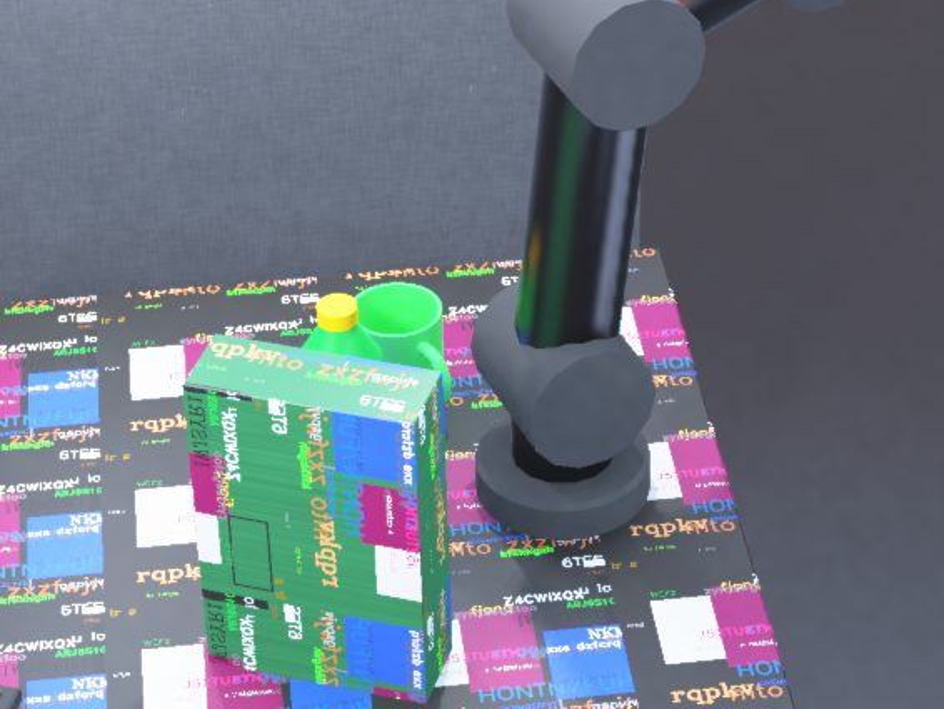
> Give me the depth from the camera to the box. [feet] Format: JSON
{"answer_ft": 6.7}
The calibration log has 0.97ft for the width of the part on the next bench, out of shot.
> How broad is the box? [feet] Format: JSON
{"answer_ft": 0.6}
